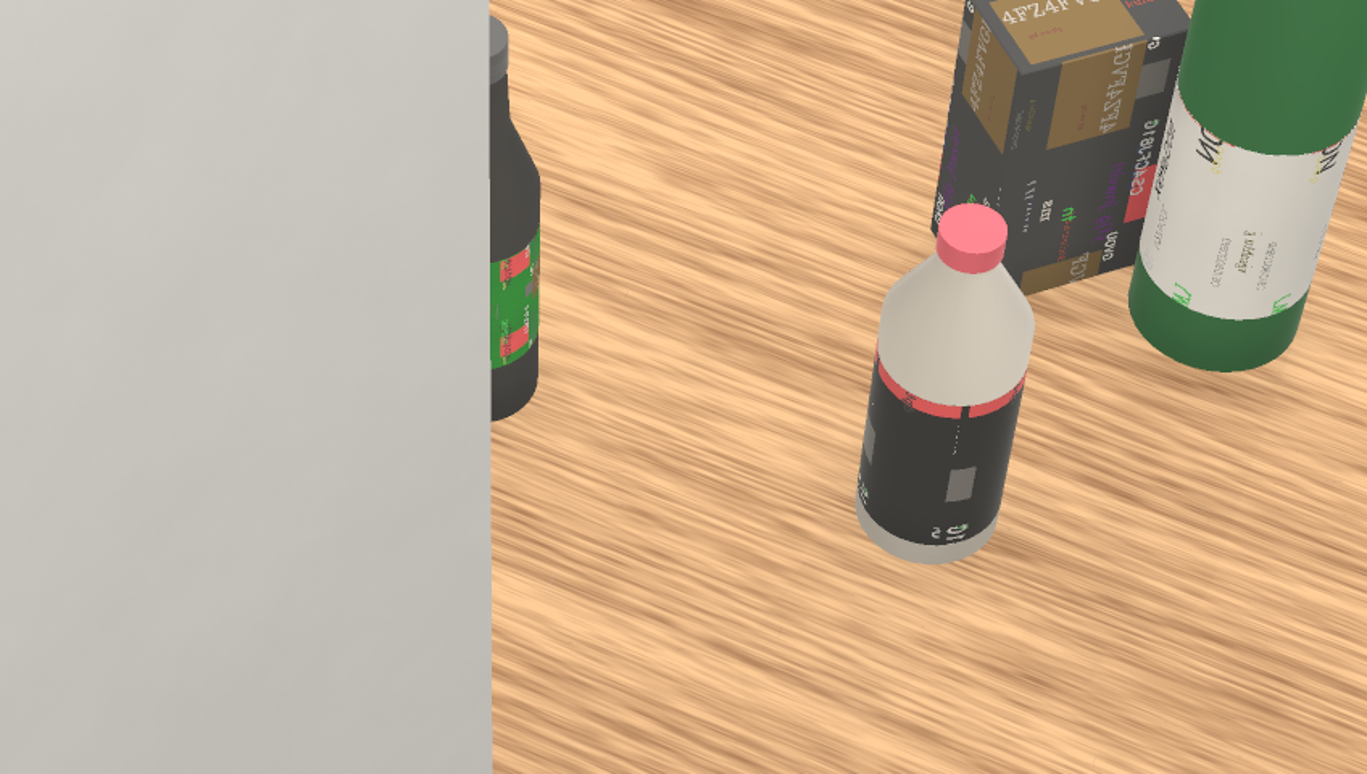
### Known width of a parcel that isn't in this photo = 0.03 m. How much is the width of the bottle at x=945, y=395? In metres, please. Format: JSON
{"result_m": 0.07}

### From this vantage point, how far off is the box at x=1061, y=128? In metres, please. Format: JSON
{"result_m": 1.51}

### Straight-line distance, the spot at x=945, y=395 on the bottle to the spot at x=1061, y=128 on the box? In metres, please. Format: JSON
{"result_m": 0.19}

